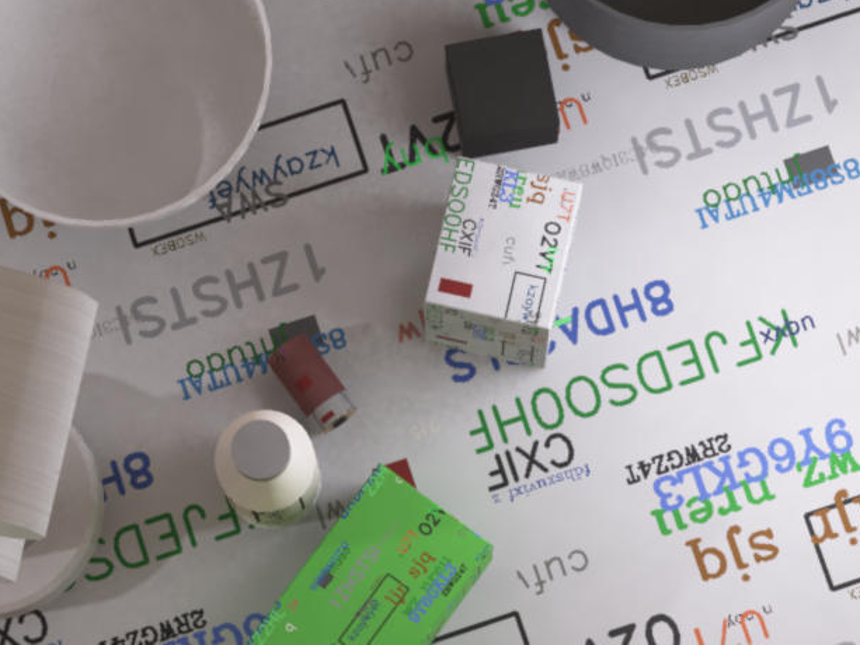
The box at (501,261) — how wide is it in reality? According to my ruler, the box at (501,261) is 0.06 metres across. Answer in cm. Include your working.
True size = 6.0 cm (given)
No estimate is needed, so the answer is 6.0 cm.
